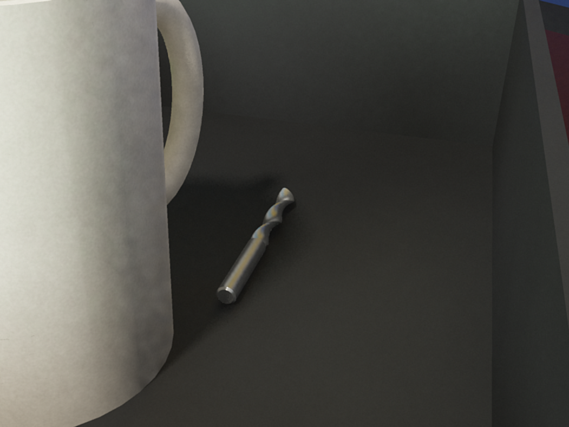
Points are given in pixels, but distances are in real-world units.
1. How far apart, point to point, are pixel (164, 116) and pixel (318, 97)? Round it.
7 centimeters.
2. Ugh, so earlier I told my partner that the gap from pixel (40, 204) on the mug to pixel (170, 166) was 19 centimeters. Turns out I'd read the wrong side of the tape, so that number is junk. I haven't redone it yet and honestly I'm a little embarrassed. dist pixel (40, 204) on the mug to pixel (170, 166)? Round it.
9 centimeters.
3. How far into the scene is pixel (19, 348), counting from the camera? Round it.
18 centimeters.
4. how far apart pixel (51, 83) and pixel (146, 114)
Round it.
3 centimeters.
